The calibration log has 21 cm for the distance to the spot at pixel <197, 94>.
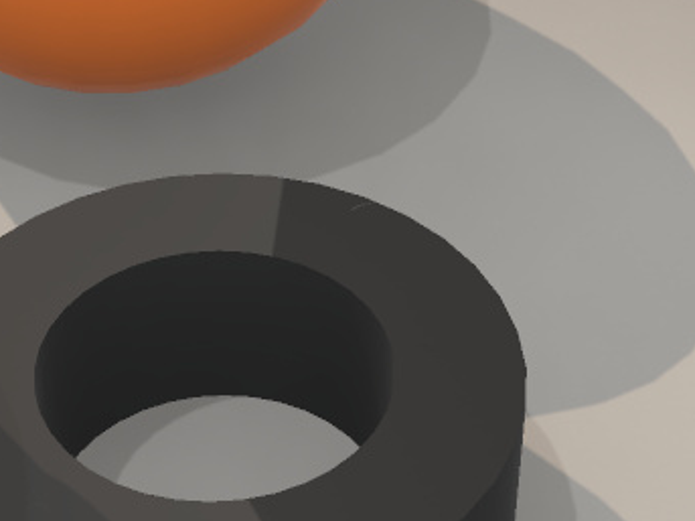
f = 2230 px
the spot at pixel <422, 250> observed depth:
17 cm
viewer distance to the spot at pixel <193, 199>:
17 cm
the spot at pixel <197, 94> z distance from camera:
21 cm
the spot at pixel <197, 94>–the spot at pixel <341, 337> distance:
5 cm
